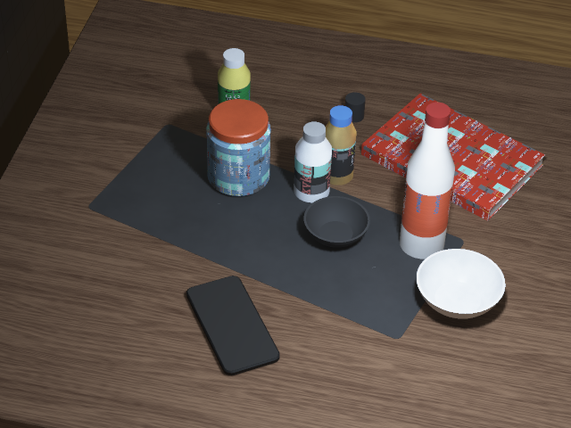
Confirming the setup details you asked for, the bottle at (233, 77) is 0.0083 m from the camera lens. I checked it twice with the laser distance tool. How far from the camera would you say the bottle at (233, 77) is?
I think there's been a mix-up: it looks like 2 m, not 0.0083 m.
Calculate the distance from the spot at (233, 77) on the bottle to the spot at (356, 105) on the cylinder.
0.2 m.
